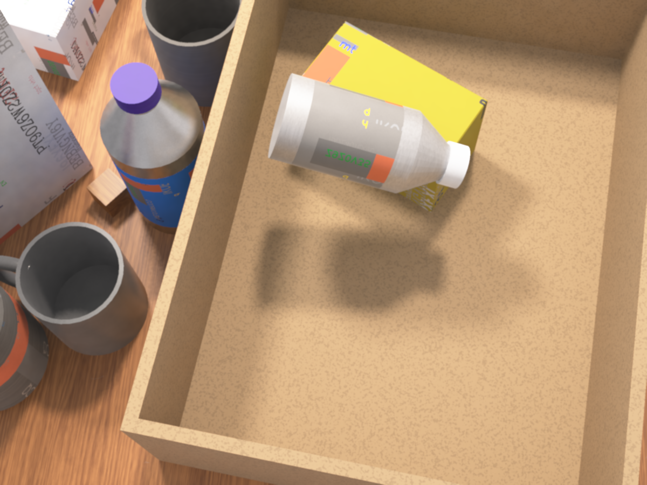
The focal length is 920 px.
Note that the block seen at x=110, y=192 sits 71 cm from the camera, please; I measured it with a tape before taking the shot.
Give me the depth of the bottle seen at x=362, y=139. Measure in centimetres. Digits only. 59.2
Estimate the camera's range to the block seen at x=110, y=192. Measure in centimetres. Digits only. 71
